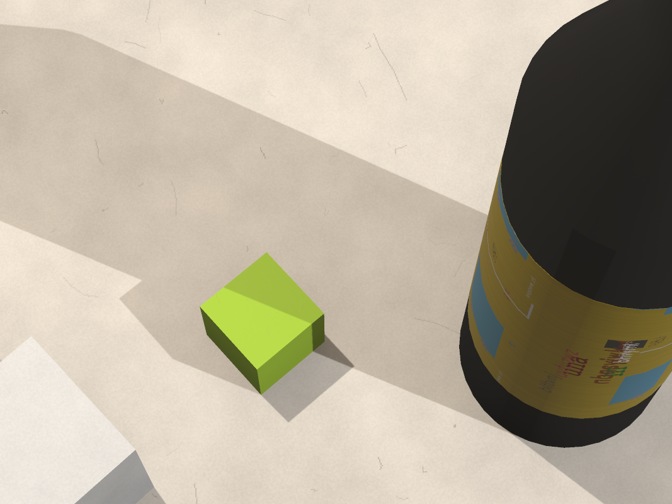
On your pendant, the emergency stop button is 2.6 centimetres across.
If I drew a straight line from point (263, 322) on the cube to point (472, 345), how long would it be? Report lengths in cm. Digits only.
7.4
